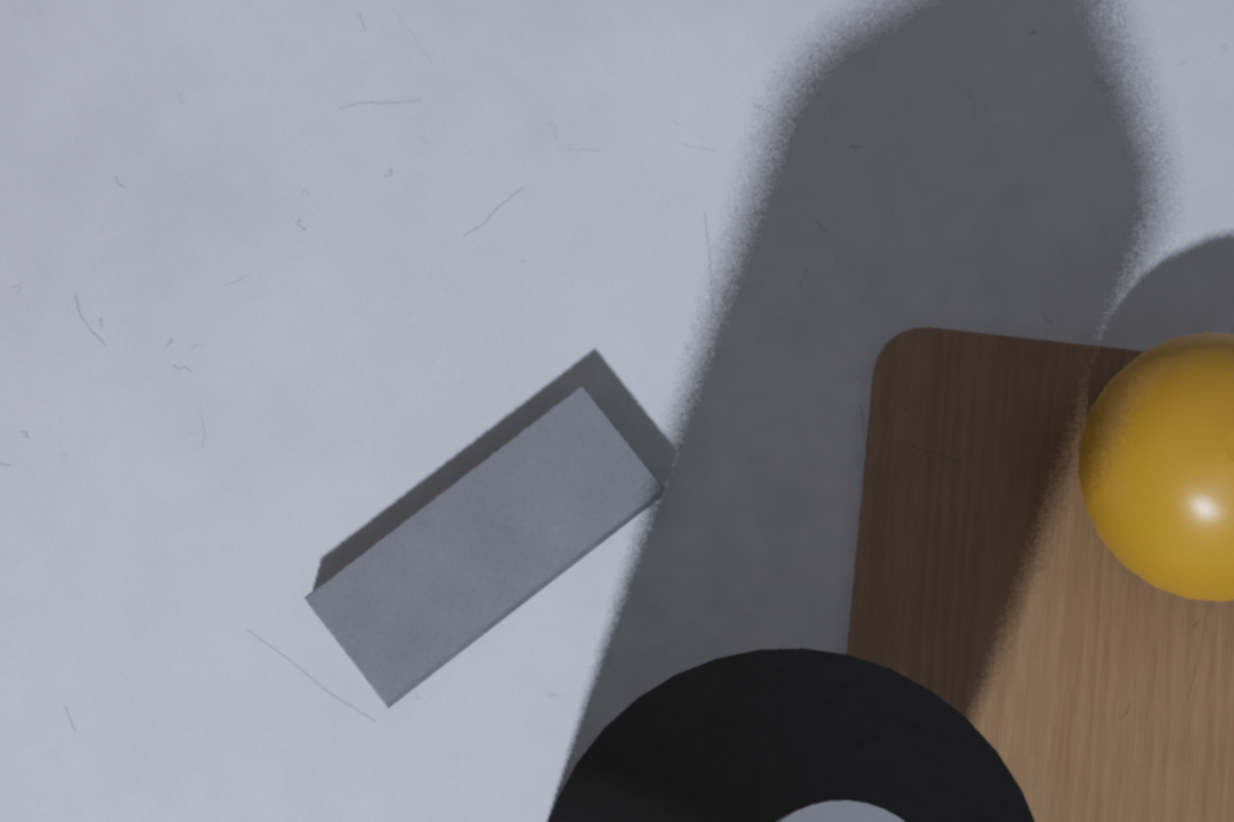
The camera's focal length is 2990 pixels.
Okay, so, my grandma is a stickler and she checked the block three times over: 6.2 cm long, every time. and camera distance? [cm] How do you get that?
Real size = 6.2 cm (as stated)
Opposite edges: (346, 652), (624, 439)
Size in the image = √((624 − 346)² + (652 − 439)²) = 350 px
Distance from the camera = focal length × real size ÷ size in the image = 2990 × 6.2 ÷ 350 = 53.0 cm
